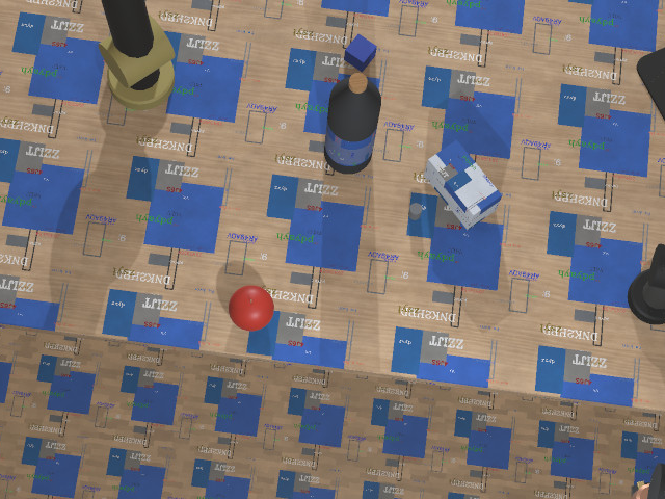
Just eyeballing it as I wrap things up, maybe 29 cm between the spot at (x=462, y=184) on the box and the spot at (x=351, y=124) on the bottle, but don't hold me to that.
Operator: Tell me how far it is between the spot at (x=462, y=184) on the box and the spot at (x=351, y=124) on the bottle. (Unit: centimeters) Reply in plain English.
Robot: Roughly 26 cm in a straight line.
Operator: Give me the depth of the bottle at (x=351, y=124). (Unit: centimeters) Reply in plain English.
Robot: 267 cm from the camera.
